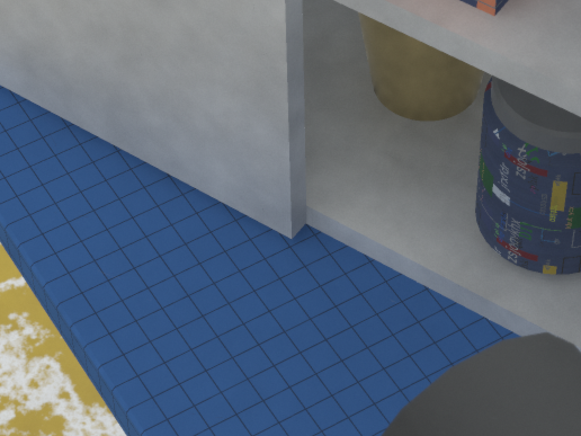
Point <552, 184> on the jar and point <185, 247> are 0.21 meters apart.
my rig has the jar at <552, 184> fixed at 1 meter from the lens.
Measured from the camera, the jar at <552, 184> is 1 meter away.
